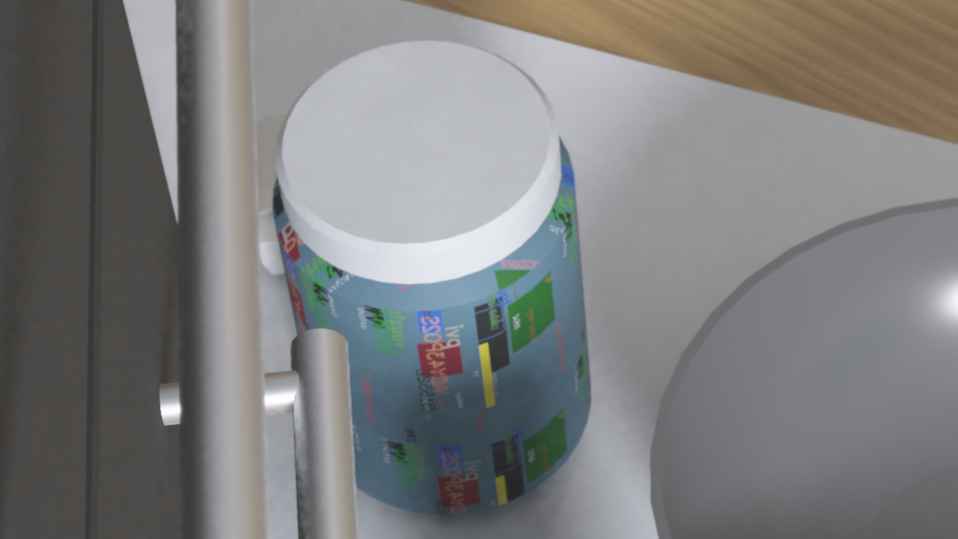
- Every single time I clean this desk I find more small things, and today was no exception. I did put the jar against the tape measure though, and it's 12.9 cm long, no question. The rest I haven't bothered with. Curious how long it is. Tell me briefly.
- The true length of the jar, not its pixel size, is 12.9 cm.
